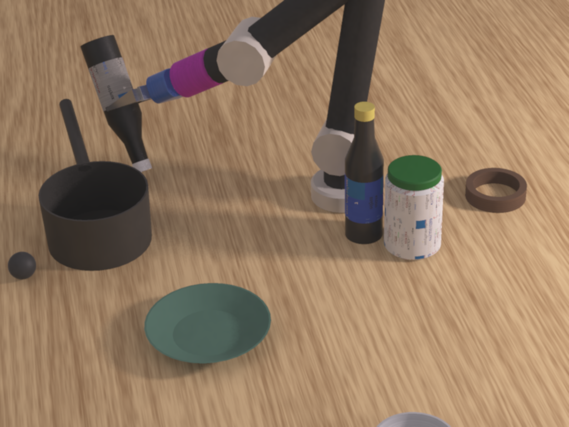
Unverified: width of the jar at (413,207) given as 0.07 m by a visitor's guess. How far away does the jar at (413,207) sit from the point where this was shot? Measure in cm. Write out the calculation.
Physical span: about 8.6 cm
Edge pixels: (384, 206), (442, 208)
Span in the image = sqrt((442 - 384)^2 + (208 - 206)^2) = 58 px
Focal length: about 1320 px
Depth = focal length * physical span / span in the image = 1320 * 8.6 / 58 = 195.7 cm
